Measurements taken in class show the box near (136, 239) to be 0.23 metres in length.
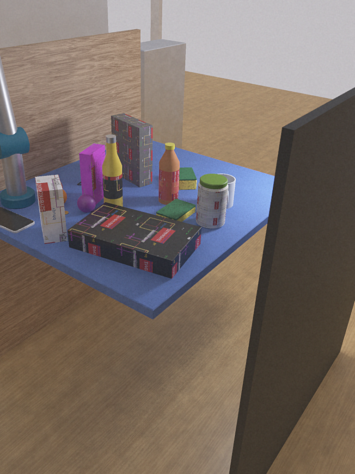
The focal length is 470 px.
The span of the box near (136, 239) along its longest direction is 0.23 metres.
